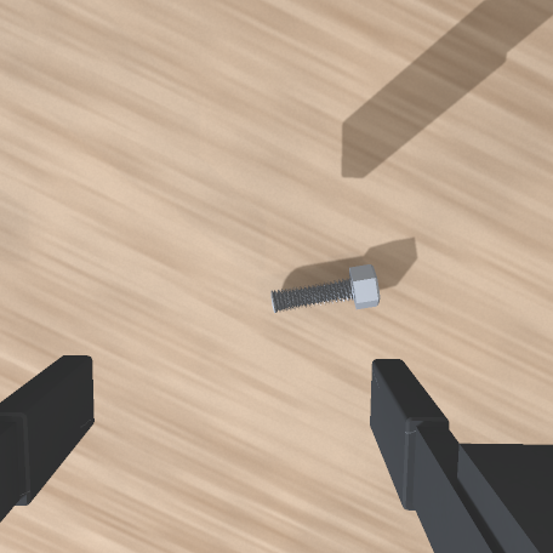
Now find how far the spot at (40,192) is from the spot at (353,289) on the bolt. roughly 11.1 centimetres
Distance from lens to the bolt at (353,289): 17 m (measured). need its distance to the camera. 17 m can't be right. It looks like about 16.9 centimetres.
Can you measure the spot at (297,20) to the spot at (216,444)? Close to 14.9 centimetres.
